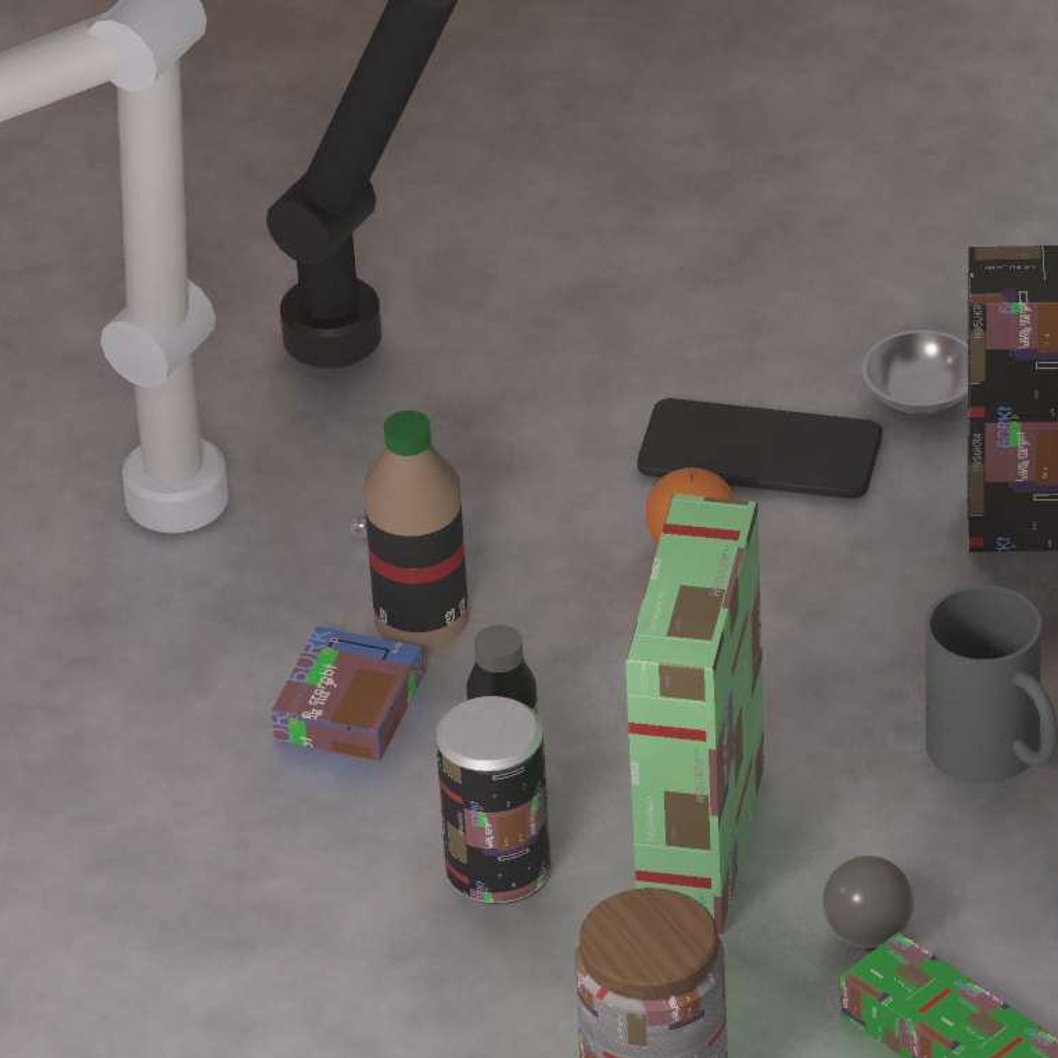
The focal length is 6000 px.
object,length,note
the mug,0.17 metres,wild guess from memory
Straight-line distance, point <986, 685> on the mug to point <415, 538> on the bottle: 0.39 metres.
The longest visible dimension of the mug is 0.12 metres.
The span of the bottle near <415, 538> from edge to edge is 0.06 metres.
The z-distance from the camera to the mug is 3.74 metres.
